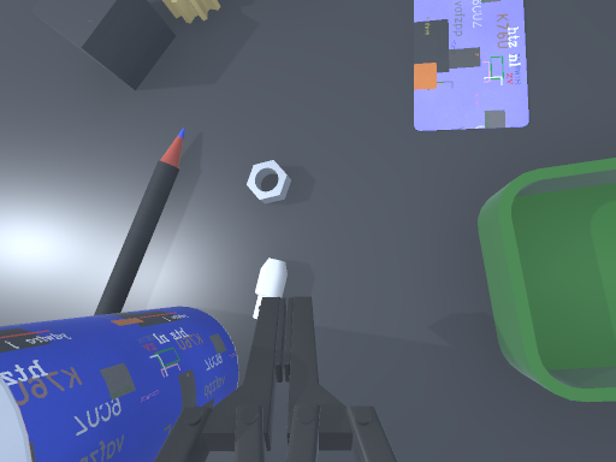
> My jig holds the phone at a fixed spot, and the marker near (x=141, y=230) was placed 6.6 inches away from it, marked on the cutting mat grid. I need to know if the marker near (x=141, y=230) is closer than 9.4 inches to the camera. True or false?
true
